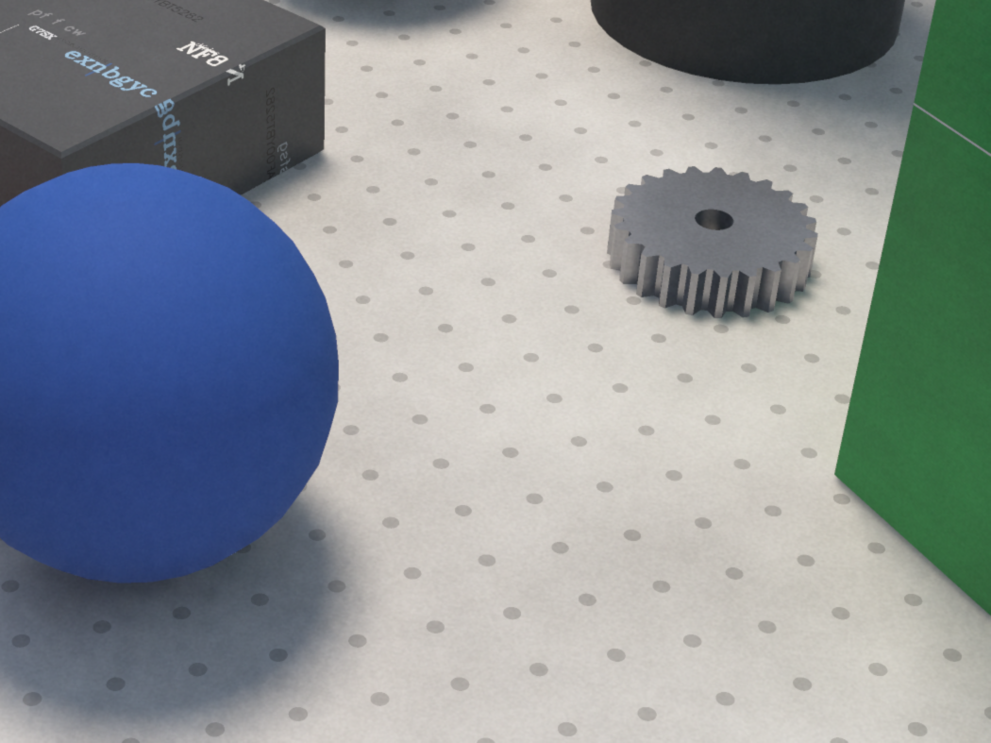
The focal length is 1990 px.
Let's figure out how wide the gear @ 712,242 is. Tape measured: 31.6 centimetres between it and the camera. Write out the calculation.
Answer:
Distance from the camera = 31.6 cm (from the question)
Endpoints: (610, 224), (811, 260)
Size in pixels = √((811 - 610)² + (260 - 224)²) = 204 px
Actual size = distance from the camera × size in pixels / focal length = 31.6 × 204 / 1990 = 3.2 cm
